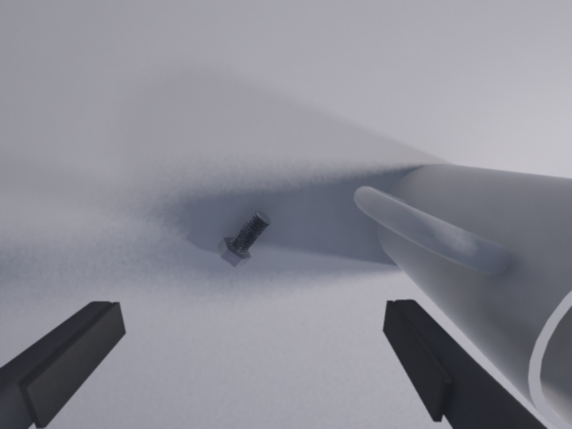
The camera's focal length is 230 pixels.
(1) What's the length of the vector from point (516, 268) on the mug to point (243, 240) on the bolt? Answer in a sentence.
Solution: I'd say 0.118 m.
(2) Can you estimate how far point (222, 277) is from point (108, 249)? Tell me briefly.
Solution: Somewhere around 0.078 m.
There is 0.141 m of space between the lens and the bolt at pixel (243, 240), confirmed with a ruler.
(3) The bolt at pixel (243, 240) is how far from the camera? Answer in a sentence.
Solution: It's 0.141 m away.
